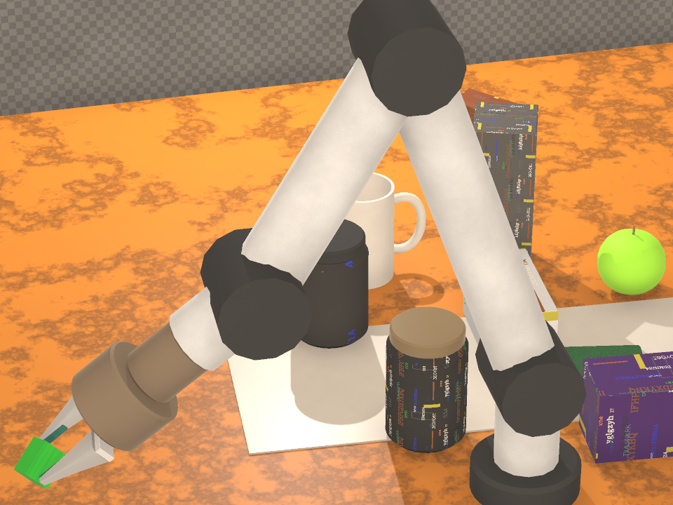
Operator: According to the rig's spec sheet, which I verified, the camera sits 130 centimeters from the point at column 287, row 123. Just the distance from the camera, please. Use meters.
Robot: 1.3 meters
